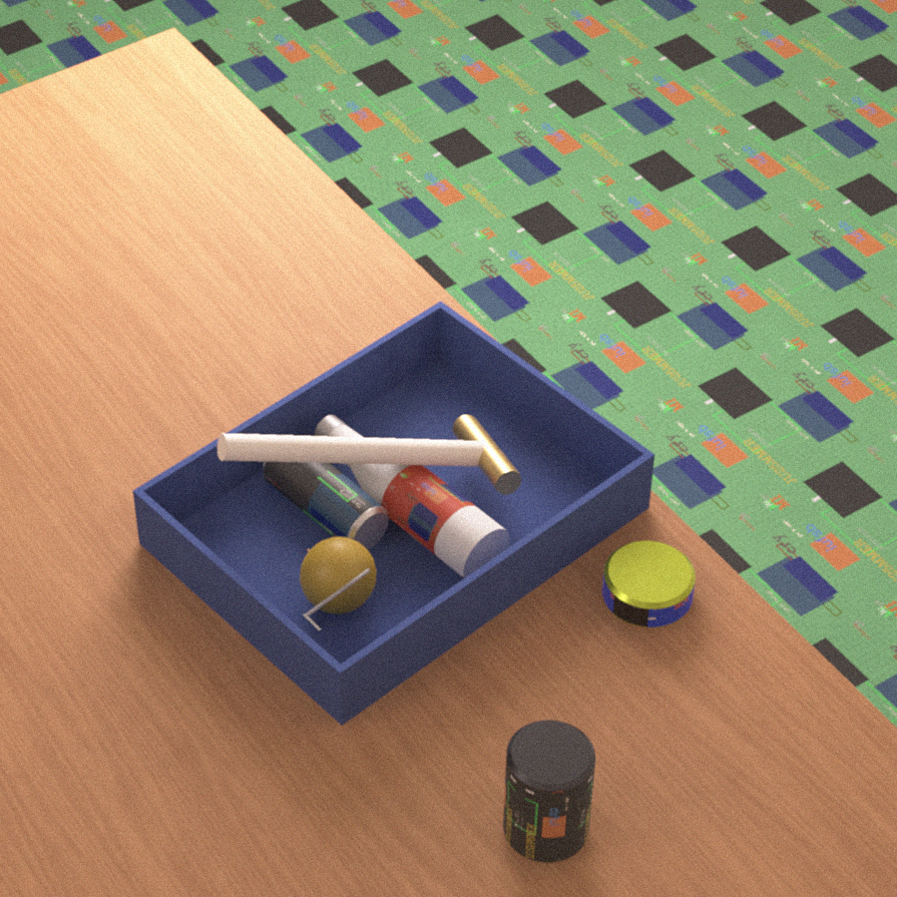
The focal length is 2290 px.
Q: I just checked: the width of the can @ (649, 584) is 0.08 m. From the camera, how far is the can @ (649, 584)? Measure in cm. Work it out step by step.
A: Real size = 8.0 cm (as stated)
Edge pixels: (603, 579), (694, 589)
Size in the image = sqrt((694 - 603)**2 + (589 - 579)**2) = 92 px
Distance = focal length * real size / size in the image = 2290 * 8.0 / 92 = 199.1 cm
